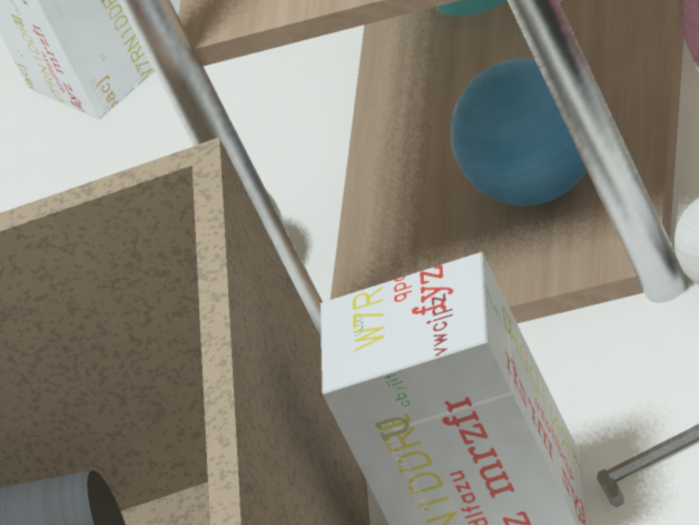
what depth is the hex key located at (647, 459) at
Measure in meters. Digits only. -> 3.03
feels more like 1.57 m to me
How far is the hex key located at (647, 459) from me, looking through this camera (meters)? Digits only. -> 3.03
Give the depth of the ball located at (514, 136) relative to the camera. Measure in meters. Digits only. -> 3.14
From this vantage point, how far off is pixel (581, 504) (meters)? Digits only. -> 3.03
